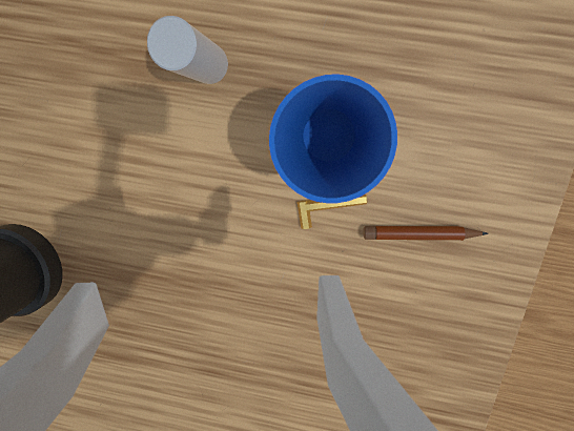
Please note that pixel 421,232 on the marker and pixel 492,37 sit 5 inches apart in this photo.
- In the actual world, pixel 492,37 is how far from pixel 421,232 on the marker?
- 5 inches.
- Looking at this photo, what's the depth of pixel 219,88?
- Around 9.4 inches.
